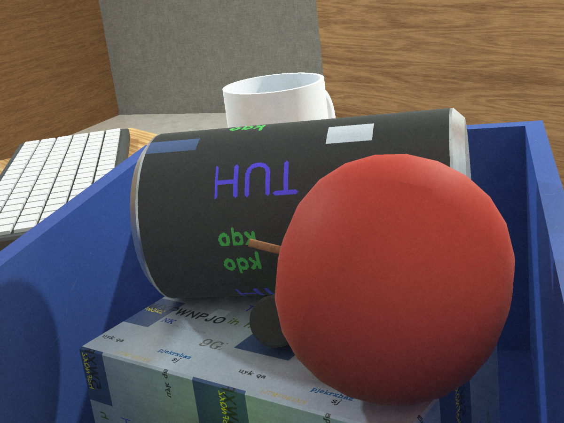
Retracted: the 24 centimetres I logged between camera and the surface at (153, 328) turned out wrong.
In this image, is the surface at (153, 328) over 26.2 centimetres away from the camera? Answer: Yep
